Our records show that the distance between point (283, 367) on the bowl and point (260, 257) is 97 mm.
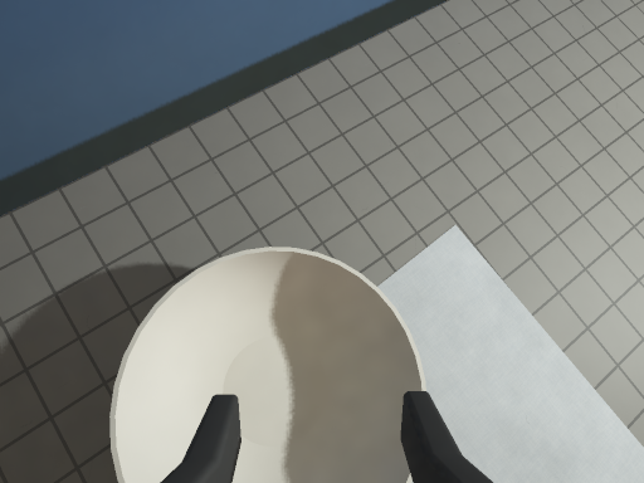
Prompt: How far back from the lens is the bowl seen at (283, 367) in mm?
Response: 308 mm

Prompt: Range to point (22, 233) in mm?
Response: 314 mm

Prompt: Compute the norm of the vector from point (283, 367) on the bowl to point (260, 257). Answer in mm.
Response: 97 mm

